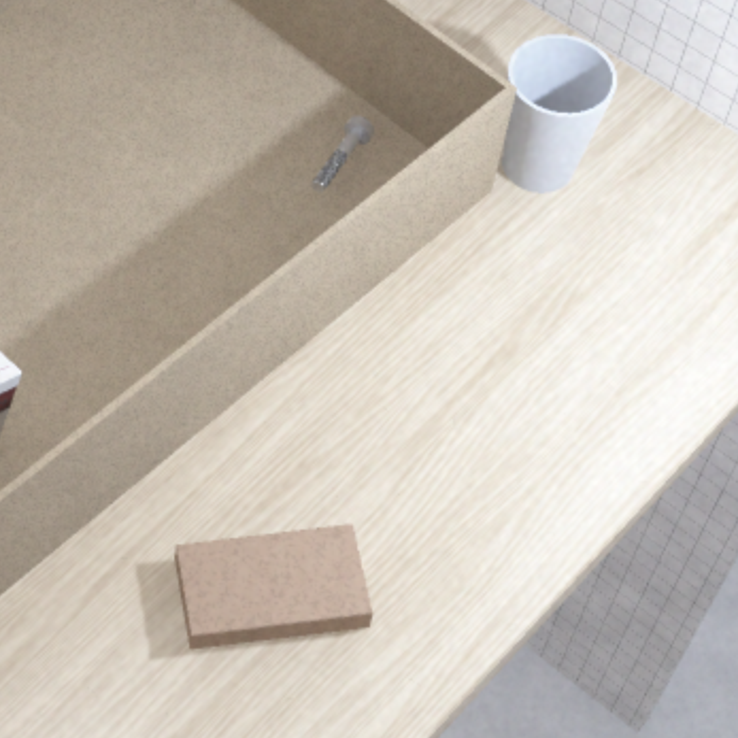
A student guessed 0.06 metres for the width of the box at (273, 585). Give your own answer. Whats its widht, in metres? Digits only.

0.07

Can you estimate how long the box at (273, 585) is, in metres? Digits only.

0.12

